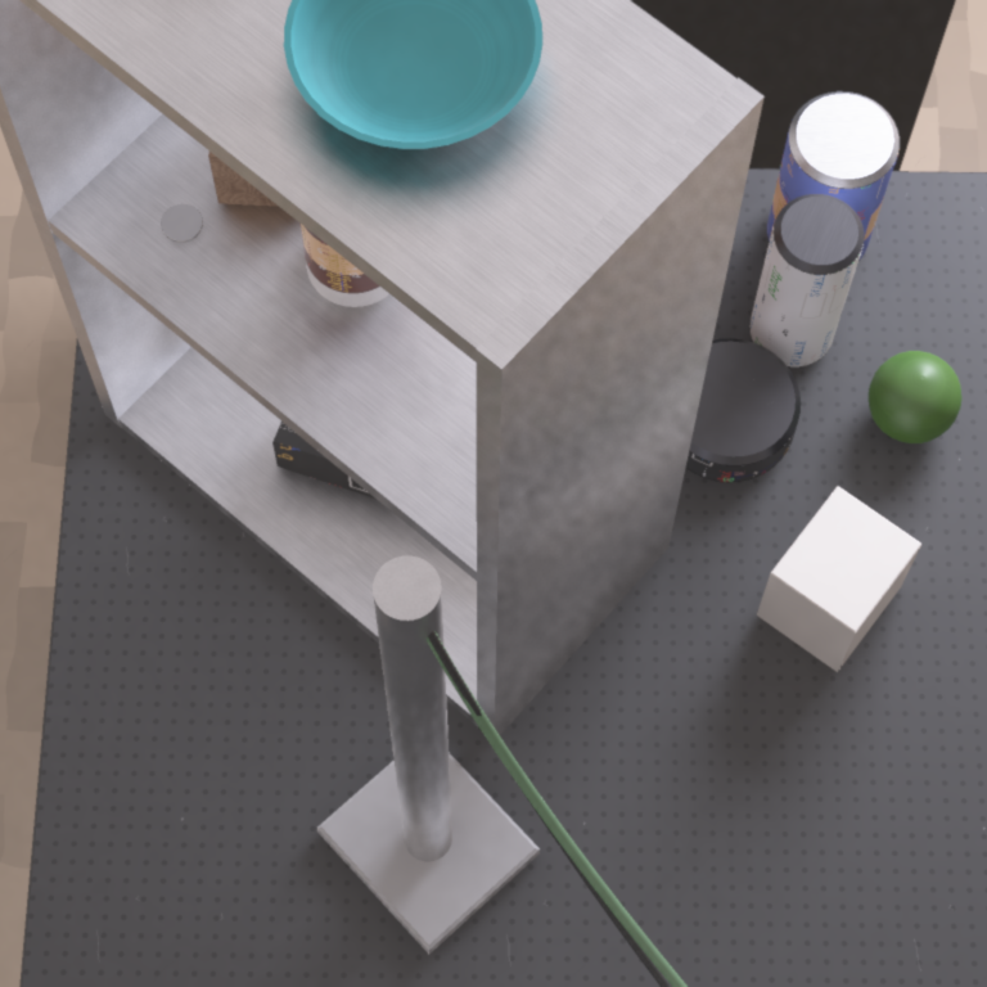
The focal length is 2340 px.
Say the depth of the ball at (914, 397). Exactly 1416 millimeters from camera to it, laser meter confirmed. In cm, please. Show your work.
Depth ≈ 141.6 cm (your figure)
There's nothing to calculate: the depth is 141.6 cm.
